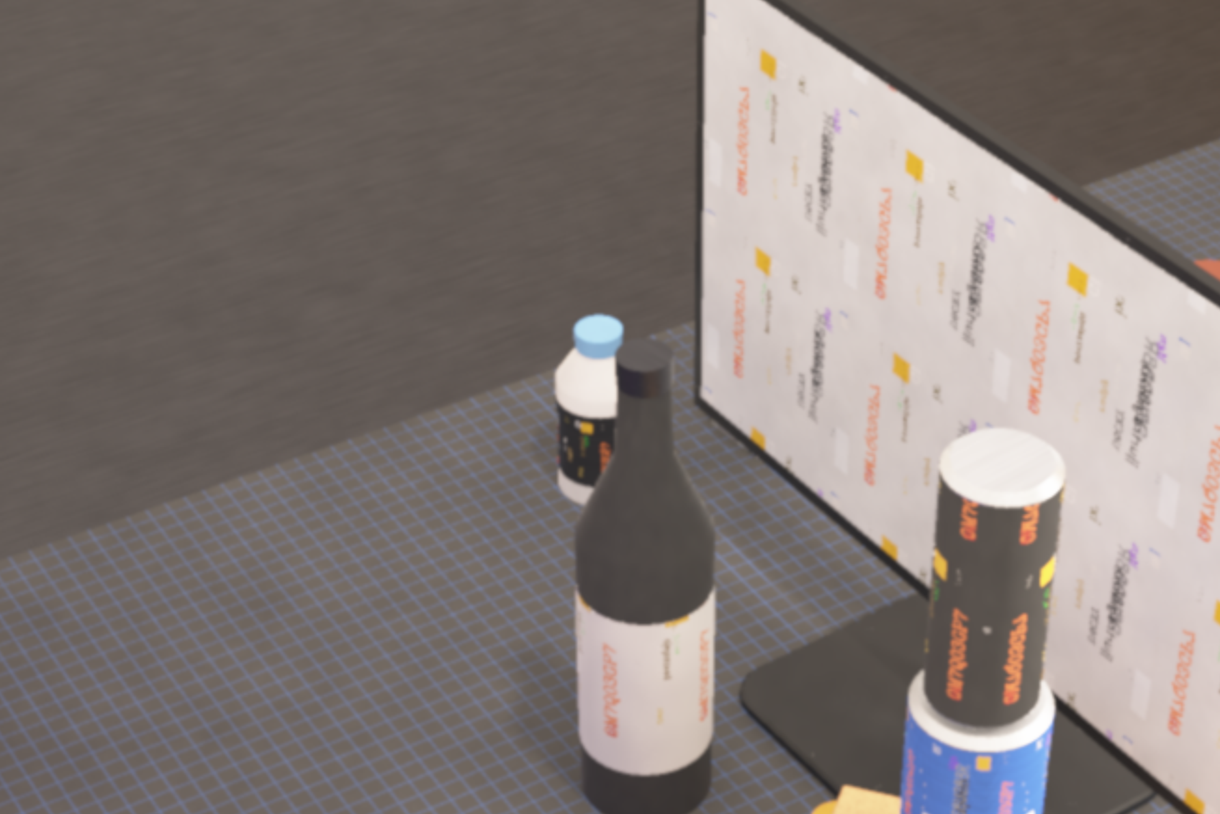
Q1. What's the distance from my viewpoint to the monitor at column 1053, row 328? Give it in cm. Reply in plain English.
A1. The monitor at column 1053, row 328 sits 142.4 cm from the camera.

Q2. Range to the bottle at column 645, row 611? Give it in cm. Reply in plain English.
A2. The camera sees the bottle at column 645, row 611 at a depth of 150.5 cm.

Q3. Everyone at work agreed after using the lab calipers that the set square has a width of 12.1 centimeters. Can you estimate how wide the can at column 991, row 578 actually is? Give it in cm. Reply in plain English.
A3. Measured across, the can at column 991, row 578 comes to 5.1 cm.

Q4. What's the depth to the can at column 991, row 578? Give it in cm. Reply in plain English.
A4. The z-distance from the camera to the can at column 991, row 578 is 119.4 cm.

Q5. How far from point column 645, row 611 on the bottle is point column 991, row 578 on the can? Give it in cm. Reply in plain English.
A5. The segment joining point column 991, row 578 on the can and point column 645, row 611 on the bottle has a length of 35.2 cm.

